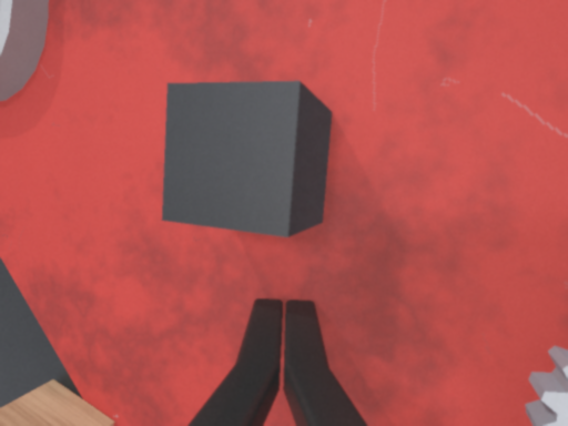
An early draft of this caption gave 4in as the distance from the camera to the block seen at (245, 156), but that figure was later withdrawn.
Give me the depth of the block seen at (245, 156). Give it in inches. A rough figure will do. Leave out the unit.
3
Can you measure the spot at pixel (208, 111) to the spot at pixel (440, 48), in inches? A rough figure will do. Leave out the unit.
3
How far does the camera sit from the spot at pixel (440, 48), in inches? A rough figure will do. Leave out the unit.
4
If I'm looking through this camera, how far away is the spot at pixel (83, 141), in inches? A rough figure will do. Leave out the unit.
6
